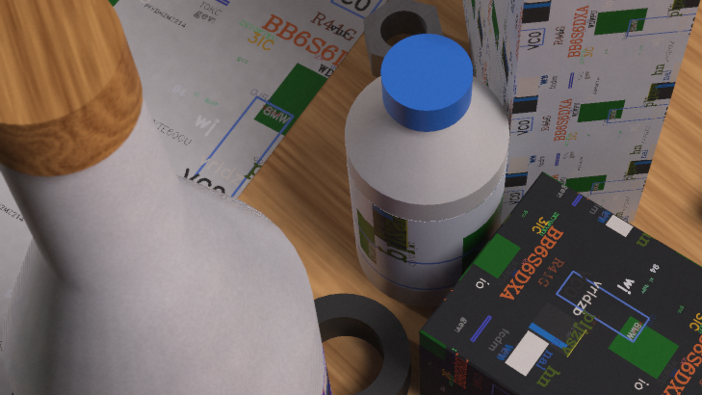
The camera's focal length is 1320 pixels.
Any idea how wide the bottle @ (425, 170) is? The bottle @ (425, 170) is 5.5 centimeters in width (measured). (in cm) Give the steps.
True span = 5.5 cm (from the question)
Answer: 5.5 cm
